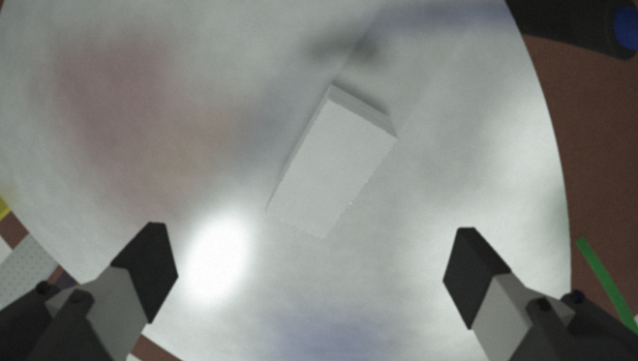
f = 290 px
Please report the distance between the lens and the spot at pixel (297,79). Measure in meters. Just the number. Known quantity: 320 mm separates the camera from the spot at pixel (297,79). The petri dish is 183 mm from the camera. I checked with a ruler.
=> 0.32
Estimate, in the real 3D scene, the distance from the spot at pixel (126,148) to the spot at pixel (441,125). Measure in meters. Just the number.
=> 0.45
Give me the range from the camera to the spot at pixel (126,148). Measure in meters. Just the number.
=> 0.385
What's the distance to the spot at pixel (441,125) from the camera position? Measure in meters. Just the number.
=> 0.331
